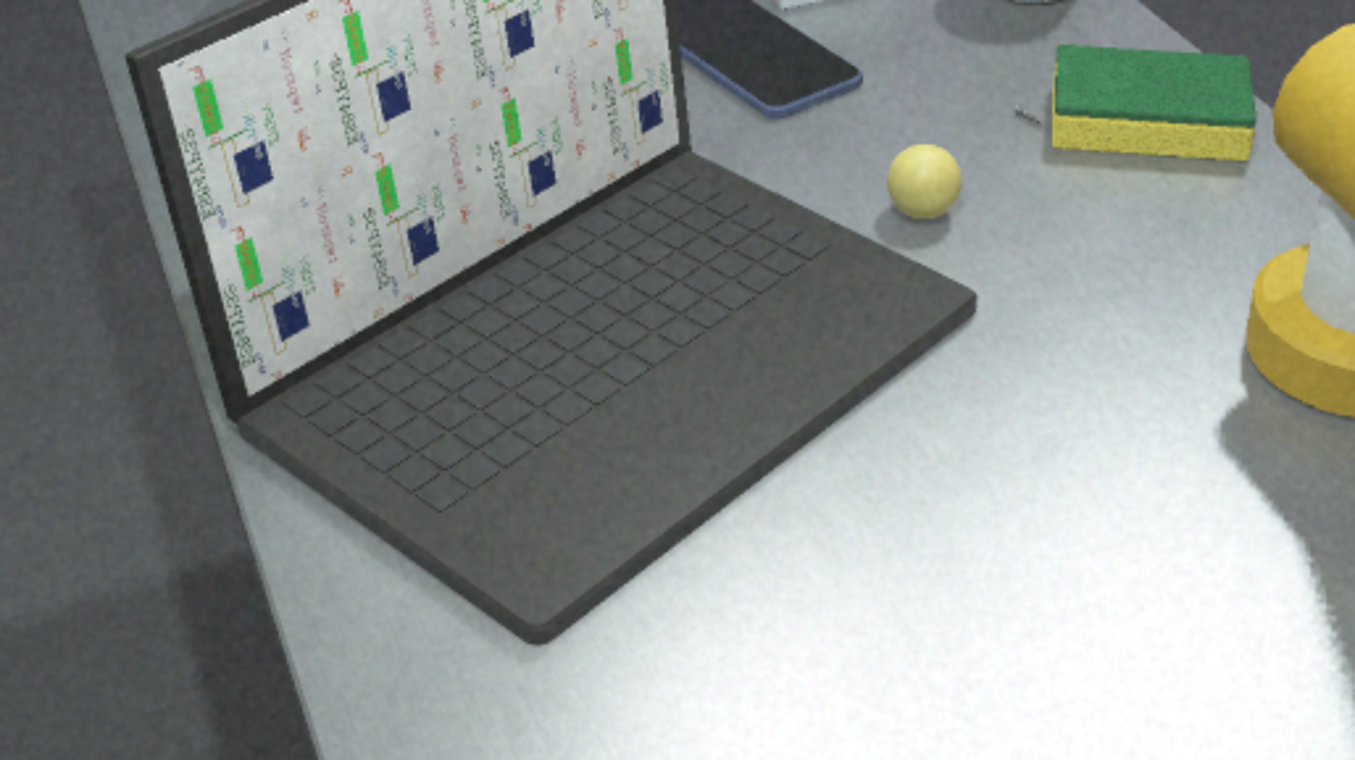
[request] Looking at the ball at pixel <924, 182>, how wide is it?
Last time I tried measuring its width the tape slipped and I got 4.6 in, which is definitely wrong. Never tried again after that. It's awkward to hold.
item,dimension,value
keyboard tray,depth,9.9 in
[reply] around 1.5 in
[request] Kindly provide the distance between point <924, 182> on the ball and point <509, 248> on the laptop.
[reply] around 8.6 in
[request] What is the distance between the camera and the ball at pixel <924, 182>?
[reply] around 39.9 in
